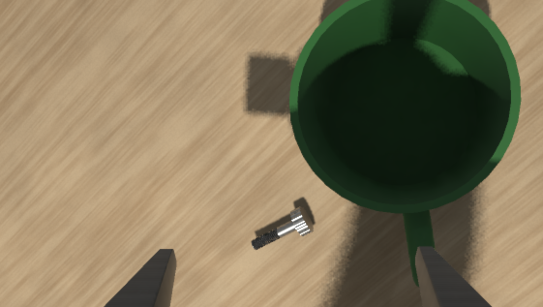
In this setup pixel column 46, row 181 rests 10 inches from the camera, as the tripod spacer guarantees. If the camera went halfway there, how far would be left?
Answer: 5 inches
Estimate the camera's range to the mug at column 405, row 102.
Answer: 8 inches
